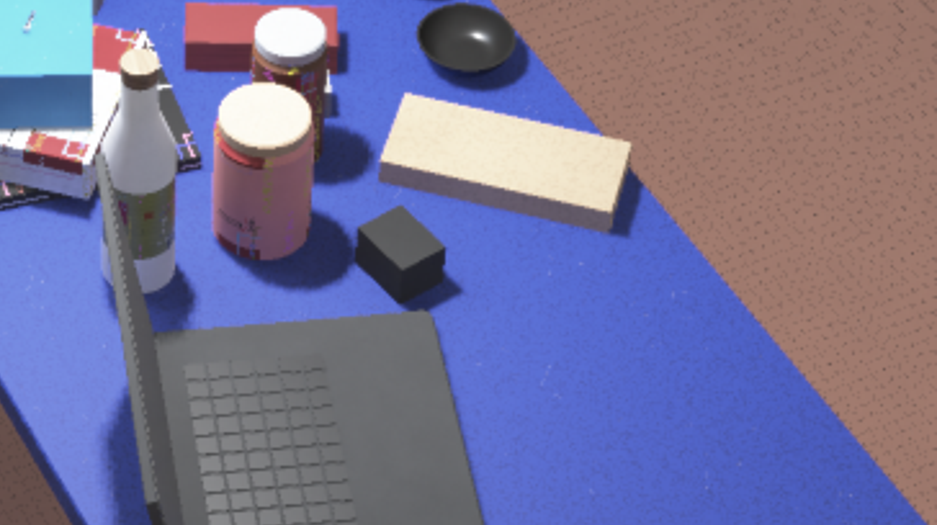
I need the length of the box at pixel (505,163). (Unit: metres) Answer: 0.2 m
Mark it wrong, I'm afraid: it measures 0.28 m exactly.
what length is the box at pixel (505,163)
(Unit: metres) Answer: 0.28 m
